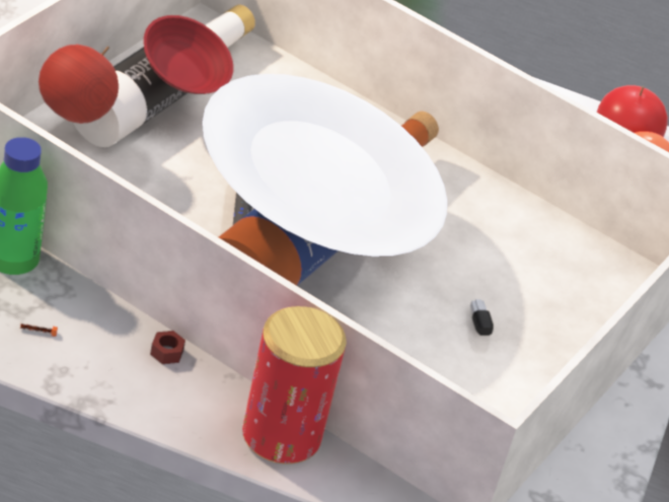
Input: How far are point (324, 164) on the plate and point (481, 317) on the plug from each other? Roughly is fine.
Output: Approximately 0.2 m
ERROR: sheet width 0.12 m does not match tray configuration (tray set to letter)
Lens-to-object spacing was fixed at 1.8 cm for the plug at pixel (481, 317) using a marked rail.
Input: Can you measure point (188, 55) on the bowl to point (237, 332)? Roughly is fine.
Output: Approximately 0.4 m
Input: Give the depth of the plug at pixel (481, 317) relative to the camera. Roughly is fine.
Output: That 1.8 cm doesn't fit this picture. I'd estimate 1.8 m.
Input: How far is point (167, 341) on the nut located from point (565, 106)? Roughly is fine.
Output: Approximately 0.4 m
